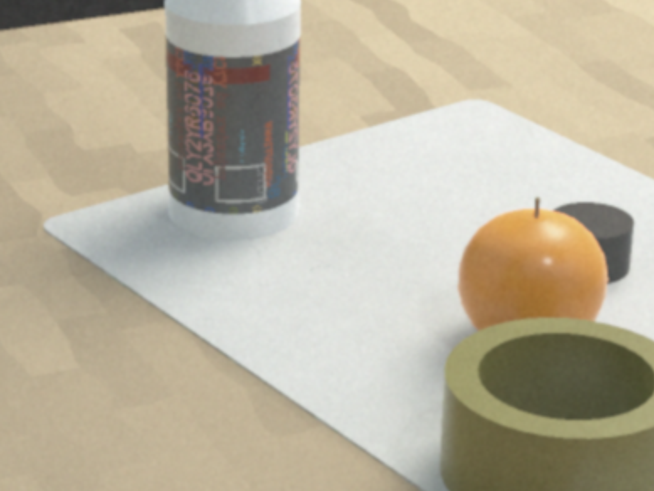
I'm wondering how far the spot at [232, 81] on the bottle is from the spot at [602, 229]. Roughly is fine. Around 0.2 meters
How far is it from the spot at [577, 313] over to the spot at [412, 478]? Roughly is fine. Around 0.13 meters
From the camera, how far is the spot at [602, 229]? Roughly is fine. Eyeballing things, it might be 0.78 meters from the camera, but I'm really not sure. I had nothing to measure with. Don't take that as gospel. Around 1.09 meters
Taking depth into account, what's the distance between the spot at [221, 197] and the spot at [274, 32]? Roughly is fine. Around 0.09 meters
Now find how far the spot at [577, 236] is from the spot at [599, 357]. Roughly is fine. Around 0.08 meters
